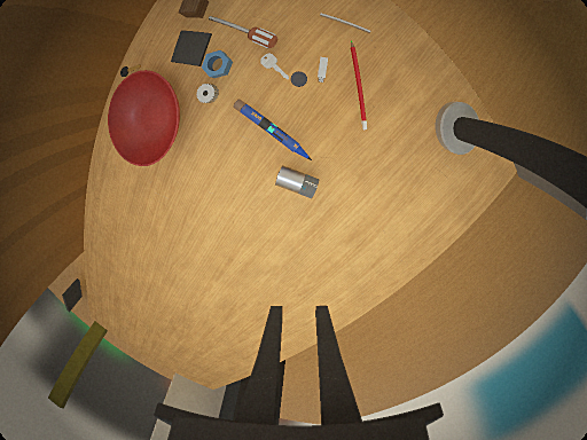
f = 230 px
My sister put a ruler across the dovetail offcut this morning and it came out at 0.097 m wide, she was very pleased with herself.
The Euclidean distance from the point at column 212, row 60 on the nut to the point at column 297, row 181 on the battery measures 0.234 m.
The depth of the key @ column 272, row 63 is 0.273 m.
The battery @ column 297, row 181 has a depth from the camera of 0.329 m.
